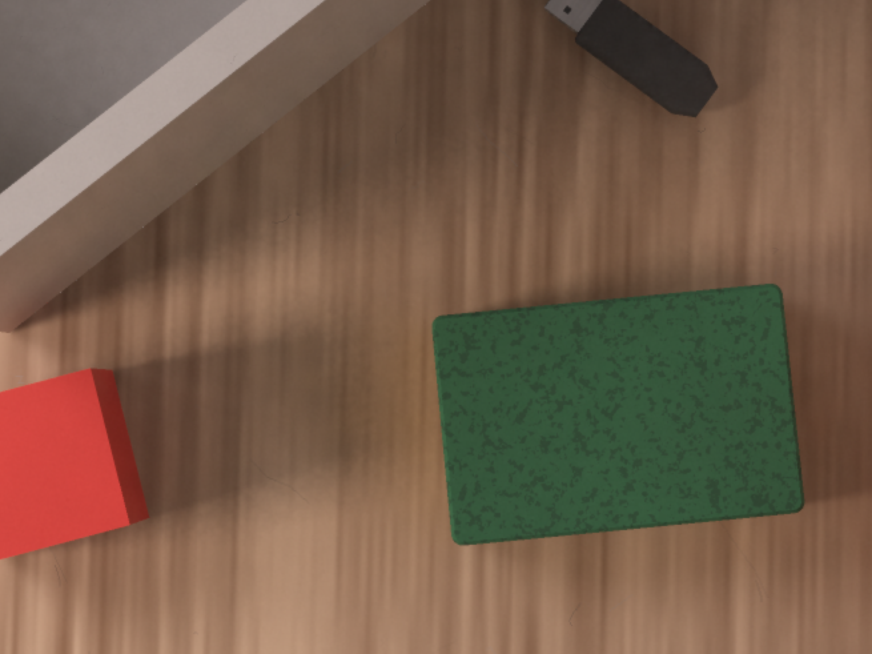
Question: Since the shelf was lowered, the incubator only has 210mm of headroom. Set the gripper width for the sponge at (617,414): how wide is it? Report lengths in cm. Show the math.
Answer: Distance from the camera ≈ 70.5 cm
Opposite edges: (606, 300), (629, 529)
Apparent span = √((629 - 606)² + (529 - 300)²) = 230 px
Focal length ≈ 2700 px
Actual span = distance from the camera × apparent span / focal length = 70.5 × 230 / 2700 = 6.0 cm
